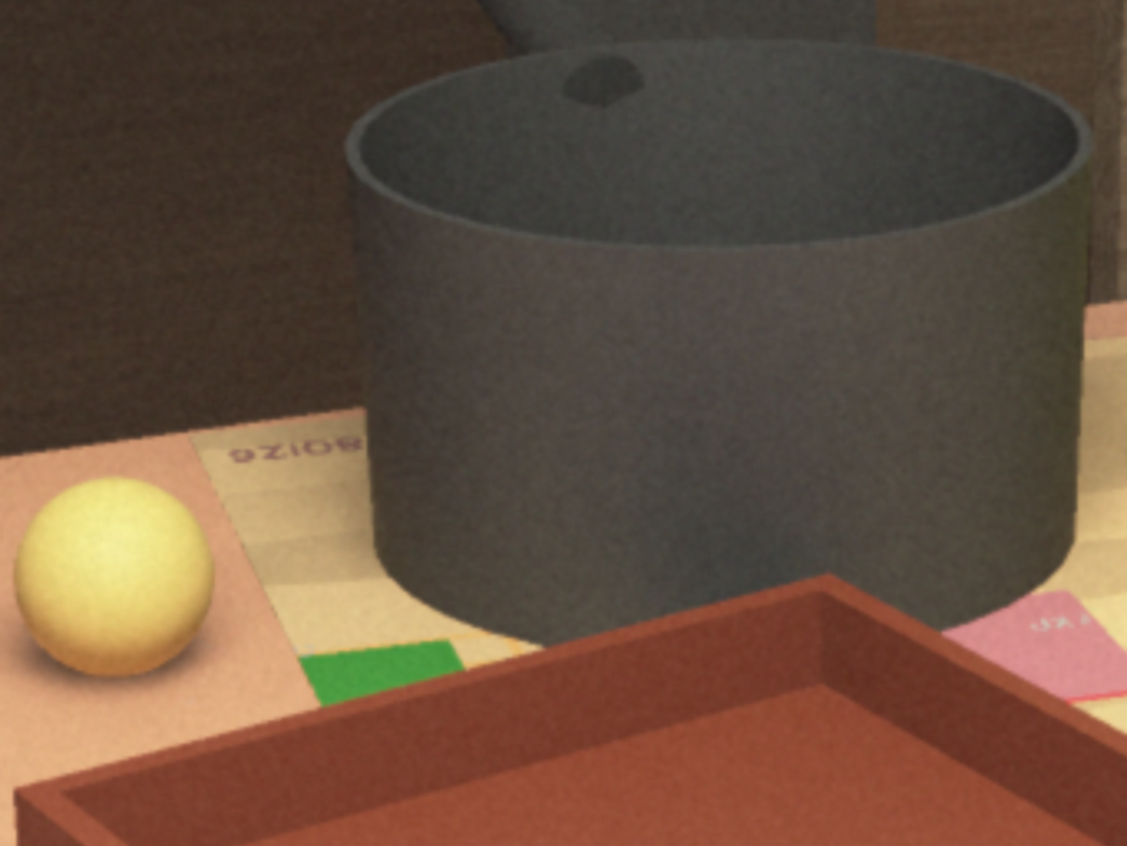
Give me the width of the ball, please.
Close to 4 cm.

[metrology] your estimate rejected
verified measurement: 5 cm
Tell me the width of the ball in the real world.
5 cm

